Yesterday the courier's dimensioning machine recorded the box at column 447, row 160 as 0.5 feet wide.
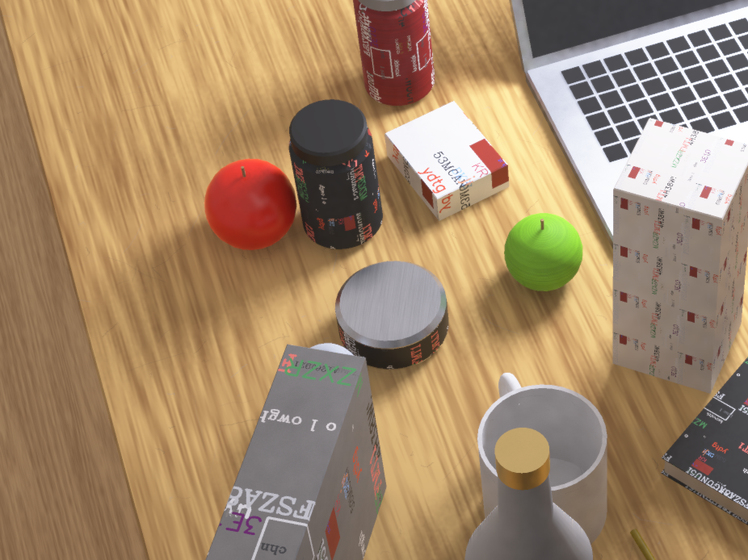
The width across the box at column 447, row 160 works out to 0.5 feet.
